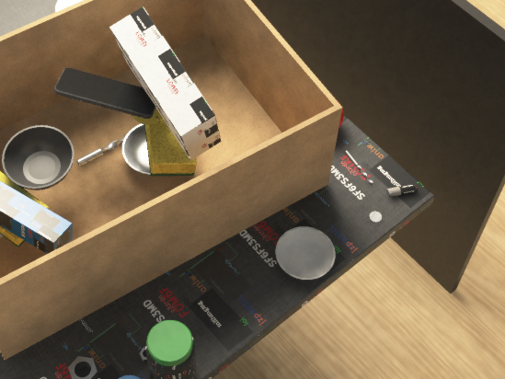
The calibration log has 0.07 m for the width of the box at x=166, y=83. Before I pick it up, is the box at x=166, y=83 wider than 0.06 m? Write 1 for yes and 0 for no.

1

